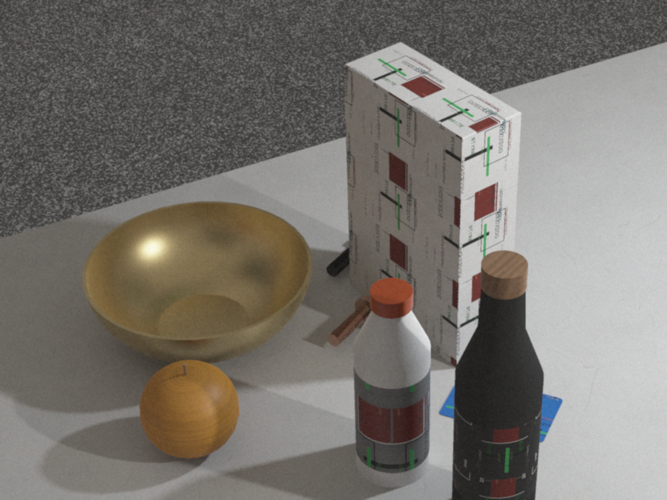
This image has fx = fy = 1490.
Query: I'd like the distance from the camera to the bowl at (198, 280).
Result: The bowl at (198, 280) is at a depth of 131.8 cm.
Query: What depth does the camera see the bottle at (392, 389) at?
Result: The bottle at (392, 389) is at a depth of 106 cm.
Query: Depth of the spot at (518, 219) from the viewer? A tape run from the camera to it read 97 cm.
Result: The range from the camera to the spot at (518, 219) is 97 cm.
